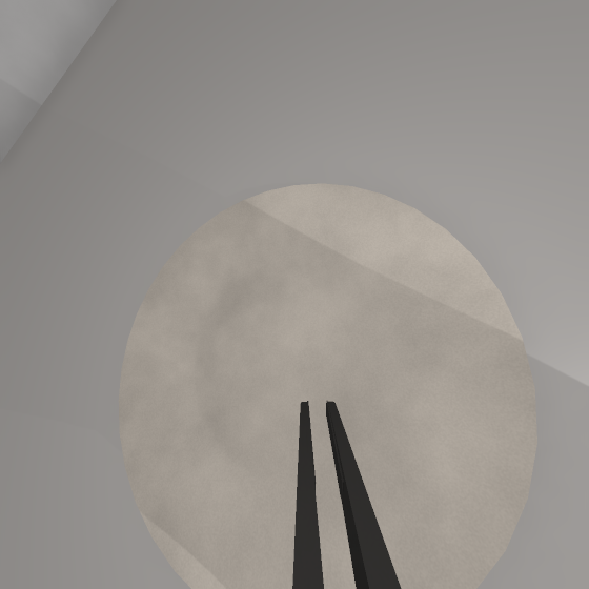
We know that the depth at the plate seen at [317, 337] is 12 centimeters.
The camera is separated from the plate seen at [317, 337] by 12 centimeters.
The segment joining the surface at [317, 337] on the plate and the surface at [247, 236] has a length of 8 centimeters.
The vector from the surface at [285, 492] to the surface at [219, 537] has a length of 3 centimeters.
